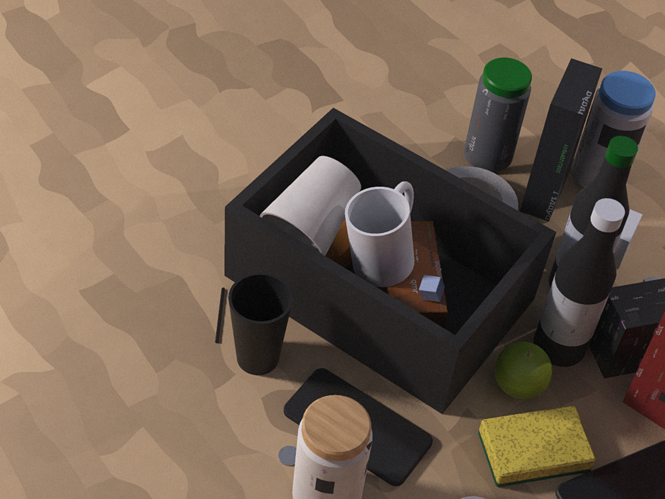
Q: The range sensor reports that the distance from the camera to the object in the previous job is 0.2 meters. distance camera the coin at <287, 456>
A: I'd estimate 1.28 meters.
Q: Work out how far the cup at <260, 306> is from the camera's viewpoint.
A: Looks like 1.33 meters.
